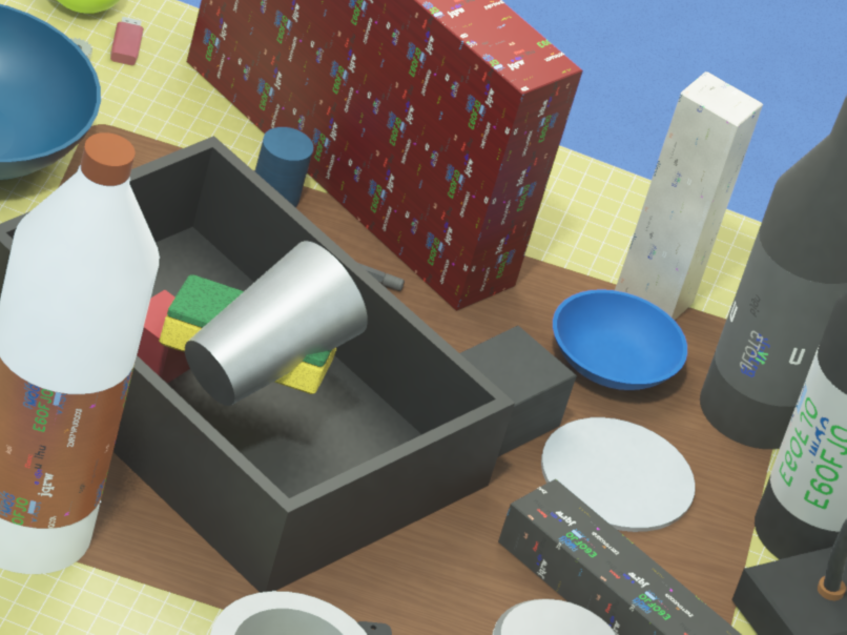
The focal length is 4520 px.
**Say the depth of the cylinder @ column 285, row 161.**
roughly 310 centimeters

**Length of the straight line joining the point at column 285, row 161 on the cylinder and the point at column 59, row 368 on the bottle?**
roughly 44 centimeters

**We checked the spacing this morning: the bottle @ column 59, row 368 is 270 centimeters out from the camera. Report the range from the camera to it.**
270 centimeters

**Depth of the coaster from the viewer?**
roughly 298 centimeters

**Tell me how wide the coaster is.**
roughly 10 centimeters

